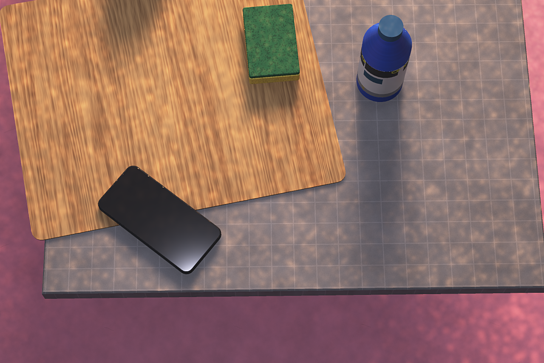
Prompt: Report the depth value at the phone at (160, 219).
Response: About 5 feet.

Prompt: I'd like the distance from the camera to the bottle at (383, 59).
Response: About 4.9 feet.

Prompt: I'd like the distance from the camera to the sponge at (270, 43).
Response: About 5.2 feet.

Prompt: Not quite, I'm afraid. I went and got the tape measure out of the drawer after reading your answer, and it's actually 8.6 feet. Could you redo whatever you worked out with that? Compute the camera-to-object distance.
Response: 8.6 feet.

